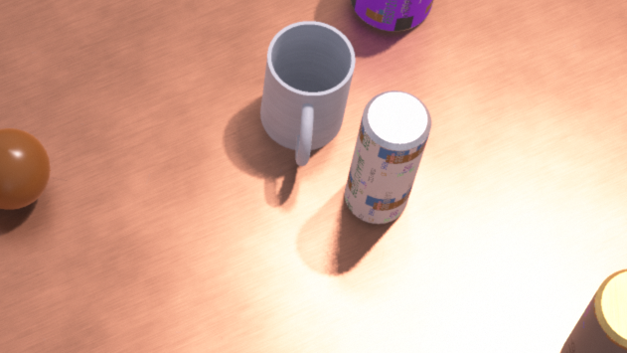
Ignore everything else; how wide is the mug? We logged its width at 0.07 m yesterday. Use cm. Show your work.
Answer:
Real span = 7.0 cm (as stated)
No estimate is needed, so the answer is 7.0 cm.
